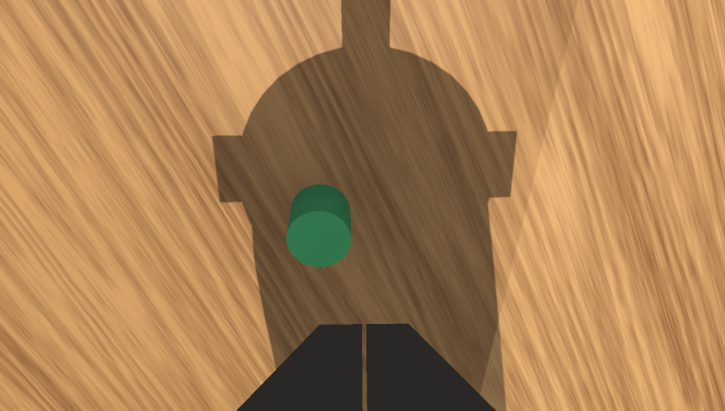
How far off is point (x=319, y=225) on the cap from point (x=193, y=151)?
5.4 cm.
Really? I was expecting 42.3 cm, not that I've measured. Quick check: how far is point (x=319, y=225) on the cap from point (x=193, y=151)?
5.4 cm.
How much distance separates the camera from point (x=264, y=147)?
24 cm.
